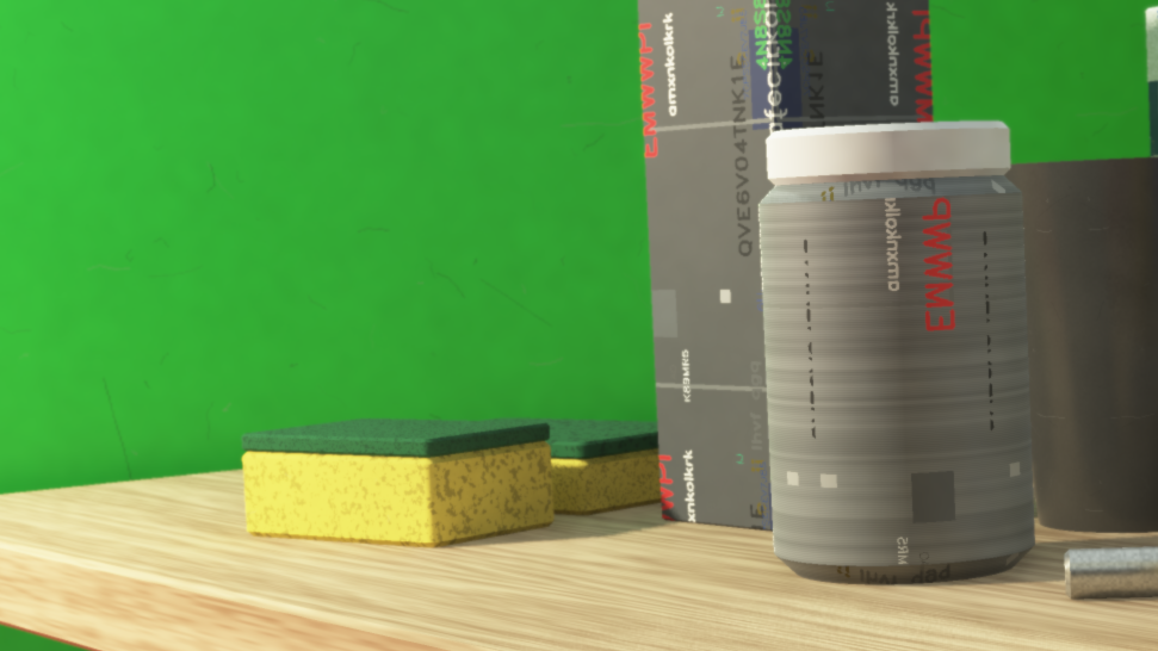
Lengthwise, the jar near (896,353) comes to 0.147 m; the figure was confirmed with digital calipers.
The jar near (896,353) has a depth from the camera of 0.82 m.
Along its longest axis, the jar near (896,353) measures 0.147 m.
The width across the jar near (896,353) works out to 0.086 m.
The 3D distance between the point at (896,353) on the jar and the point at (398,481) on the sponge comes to 0.247 m.
